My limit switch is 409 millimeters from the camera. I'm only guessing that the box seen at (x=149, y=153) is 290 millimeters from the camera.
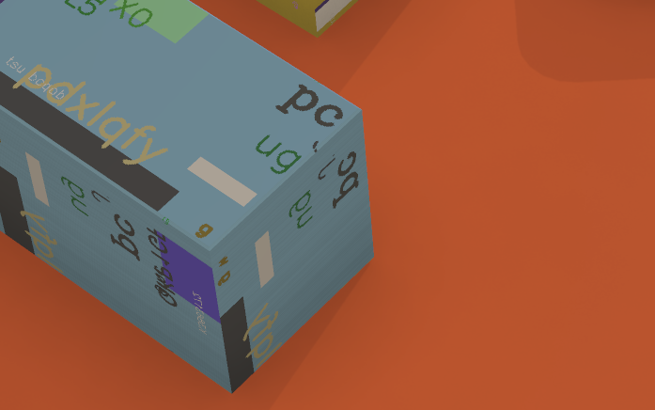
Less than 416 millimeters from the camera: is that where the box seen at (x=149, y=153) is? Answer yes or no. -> no
